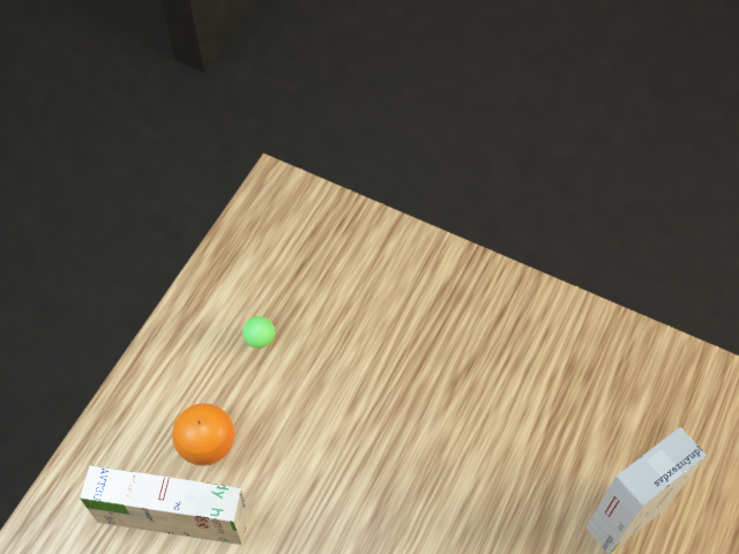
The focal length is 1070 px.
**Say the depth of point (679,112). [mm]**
2619 mm

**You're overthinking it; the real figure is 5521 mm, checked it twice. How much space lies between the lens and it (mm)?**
5521 mm

